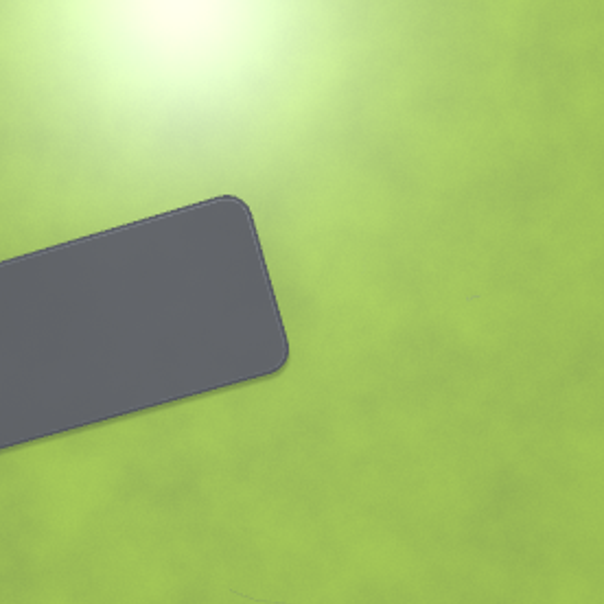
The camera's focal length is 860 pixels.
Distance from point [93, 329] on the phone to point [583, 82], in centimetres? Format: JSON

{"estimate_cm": 20.4}

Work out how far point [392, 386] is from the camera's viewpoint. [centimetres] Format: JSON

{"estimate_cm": 33.7}

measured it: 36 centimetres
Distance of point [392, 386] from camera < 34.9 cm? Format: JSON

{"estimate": false}

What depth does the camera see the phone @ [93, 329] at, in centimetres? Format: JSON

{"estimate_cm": 34.2}

